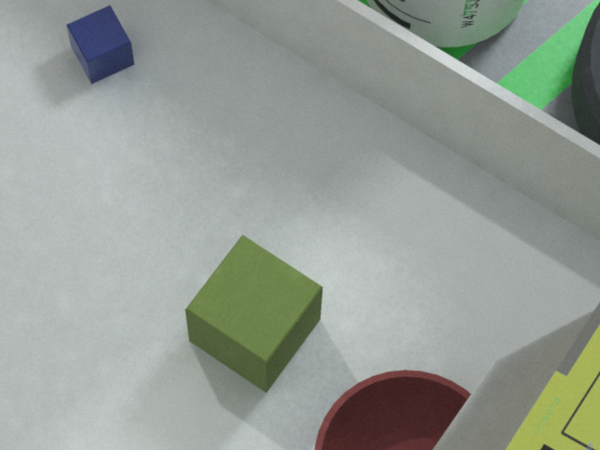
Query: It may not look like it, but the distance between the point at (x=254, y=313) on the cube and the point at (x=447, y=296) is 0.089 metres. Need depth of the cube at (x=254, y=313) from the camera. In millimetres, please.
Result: 670
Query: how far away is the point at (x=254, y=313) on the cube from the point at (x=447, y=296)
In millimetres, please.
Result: 89
